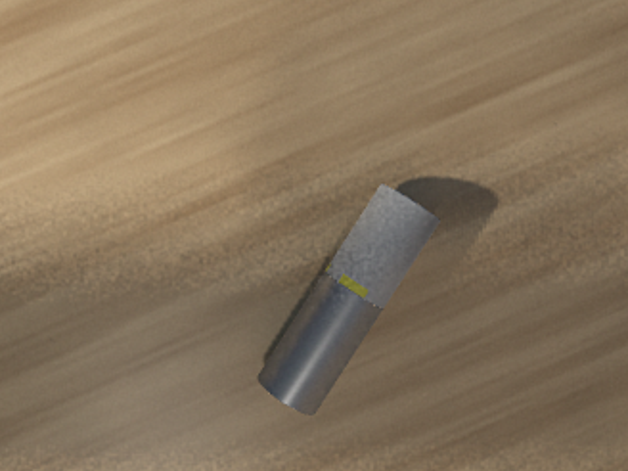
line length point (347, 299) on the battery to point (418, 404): 0.051 metres
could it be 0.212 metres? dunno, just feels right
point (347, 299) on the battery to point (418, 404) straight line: 0.051 metres
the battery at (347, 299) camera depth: 0.213 metres
